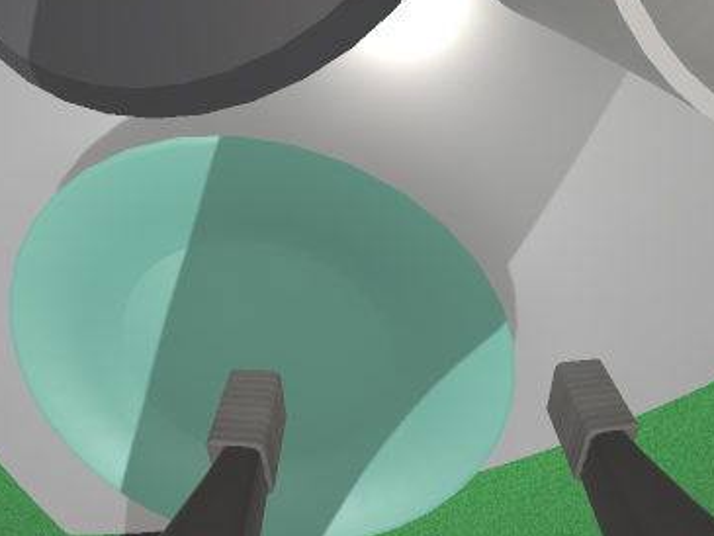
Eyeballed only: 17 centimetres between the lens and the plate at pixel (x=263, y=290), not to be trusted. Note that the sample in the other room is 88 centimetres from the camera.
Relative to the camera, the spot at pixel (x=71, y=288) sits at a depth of 18.9 centimetres.
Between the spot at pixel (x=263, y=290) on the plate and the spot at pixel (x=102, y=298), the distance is 6.5 centimetres.
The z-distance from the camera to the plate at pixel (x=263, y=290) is 19.7 centimetres.
